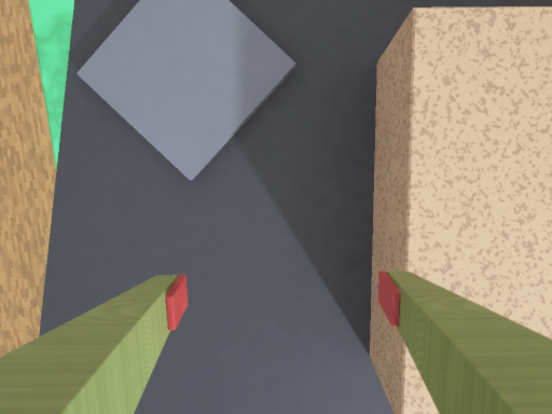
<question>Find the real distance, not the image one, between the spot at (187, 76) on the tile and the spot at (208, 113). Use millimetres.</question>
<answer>24 mm.</answer>
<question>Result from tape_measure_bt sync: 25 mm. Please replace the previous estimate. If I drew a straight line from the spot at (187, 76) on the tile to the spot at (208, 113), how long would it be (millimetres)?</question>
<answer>25 mm.</answer>
